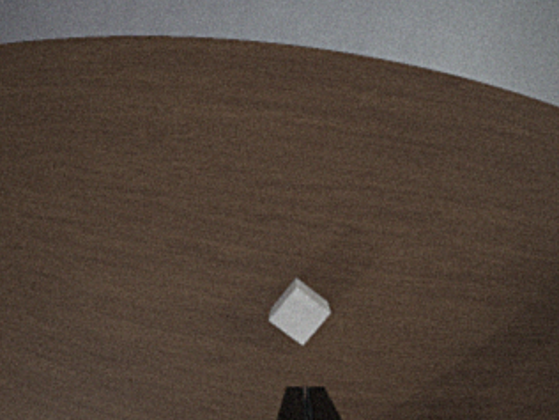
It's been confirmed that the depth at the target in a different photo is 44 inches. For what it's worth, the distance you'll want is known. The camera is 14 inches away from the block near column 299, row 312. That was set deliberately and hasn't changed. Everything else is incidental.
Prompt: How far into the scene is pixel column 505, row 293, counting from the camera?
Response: roughly 15.2 inches

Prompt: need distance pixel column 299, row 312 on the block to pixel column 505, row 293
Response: roughly 9.9 inches

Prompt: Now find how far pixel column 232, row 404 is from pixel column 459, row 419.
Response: roughly 11.4 inches

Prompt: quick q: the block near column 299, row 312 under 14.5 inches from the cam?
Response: yes

